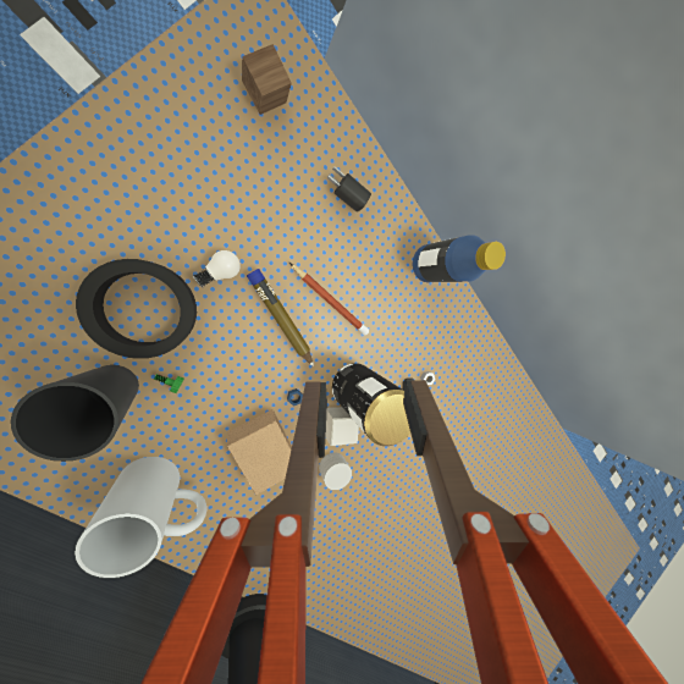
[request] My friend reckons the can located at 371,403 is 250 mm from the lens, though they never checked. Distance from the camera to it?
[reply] The can located at 371,403 sits 298 mm from the camera.
